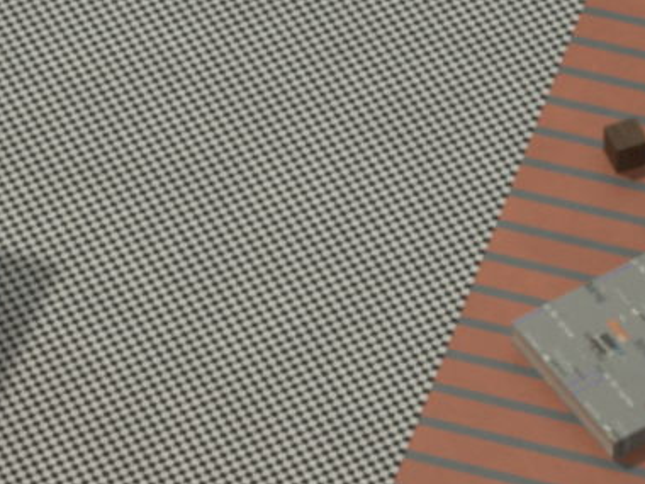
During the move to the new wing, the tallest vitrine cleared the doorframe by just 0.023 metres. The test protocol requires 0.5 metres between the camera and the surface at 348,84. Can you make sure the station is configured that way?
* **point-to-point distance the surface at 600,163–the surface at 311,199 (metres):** 1.16
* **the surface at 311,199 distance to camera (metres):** 5.35
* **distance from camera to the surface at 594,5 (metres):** 4.33
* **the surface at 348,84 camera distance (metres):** 5.45
